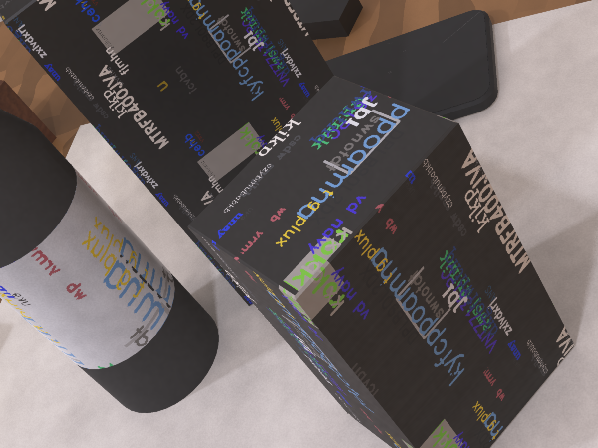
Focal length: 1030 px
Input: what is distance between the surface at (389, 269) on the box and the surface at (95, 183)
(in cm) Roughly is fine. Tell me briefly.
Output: approx 35 centimetres
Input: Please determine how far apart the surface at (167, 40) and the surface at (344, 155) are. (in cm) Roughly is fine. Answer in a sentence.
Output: It's about 11 centimetres.
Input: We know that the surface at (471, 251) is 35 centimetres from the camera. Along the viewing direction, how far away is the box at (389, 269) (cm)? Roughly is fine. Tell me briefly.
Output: Depth: 33 centimetres.
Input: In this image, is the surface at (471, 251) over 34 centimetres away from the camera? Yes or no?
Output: yes
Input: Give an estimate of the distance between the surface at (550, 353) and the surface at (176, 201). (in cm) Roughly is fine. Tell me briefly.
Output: 18 centimetres
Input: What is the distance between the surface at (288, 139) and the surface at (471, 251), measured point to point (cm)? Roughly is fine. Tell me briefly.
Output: Straight line: 7 centimetres.
